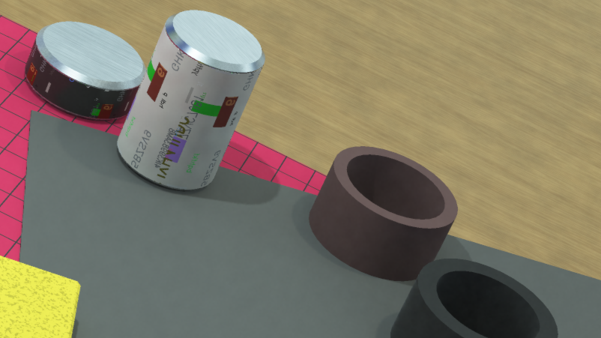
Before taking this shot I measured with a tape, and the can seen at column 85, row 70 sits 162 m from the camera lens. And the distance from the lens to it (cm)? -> That 162 m doesn't fit this picture. I'd estimate 162 cm.
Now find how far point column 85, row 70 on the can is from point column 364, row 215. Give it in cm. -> about 23 cm
